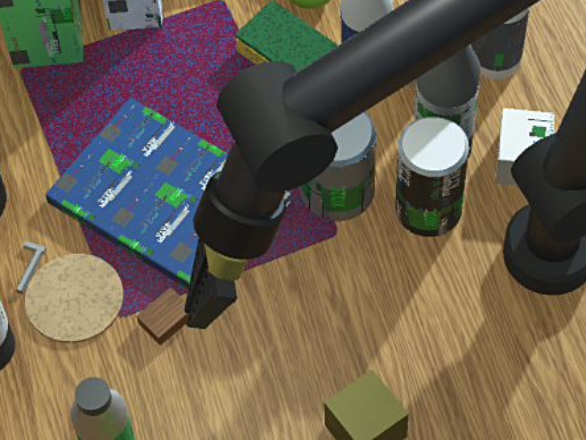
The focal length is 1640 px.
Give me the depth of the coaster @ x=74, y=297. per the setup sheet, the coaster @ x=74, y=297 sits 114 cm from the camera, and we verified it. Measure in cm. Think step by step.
Depth = 114.0 cm (from the question)
No estimate is needed, so the answer is 114.0 cm.
